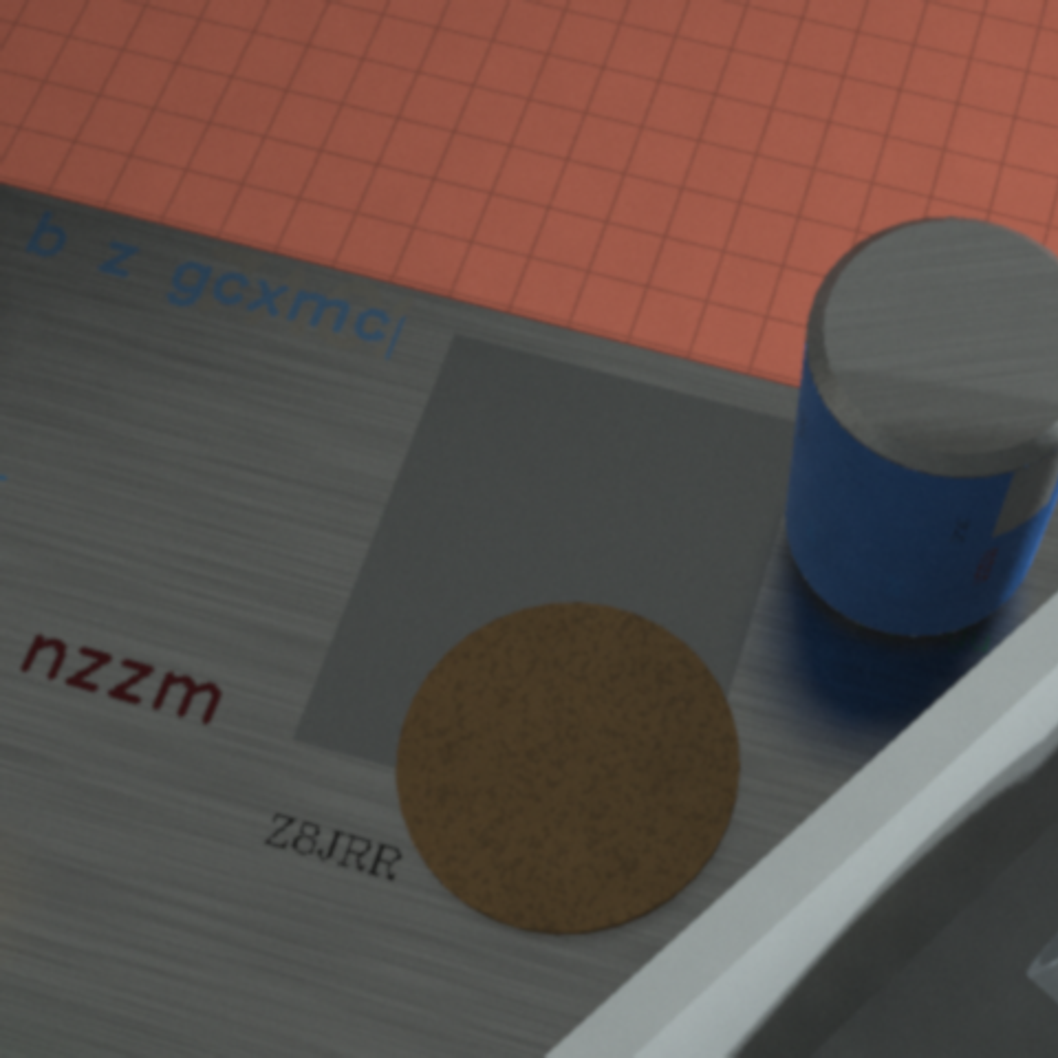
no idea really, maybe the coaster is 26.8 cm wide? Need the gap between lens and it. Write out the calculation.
Physical span ≈ 9.4 cm
Edge pixels: (397, 768), (739, 768)
Apparent span = 739 - 397 = 342 px
Focal length ≈ 1920 px
Depth = focal length × physical span / apparent span = 1920 × 9.4 / 342 = 52.8 cm
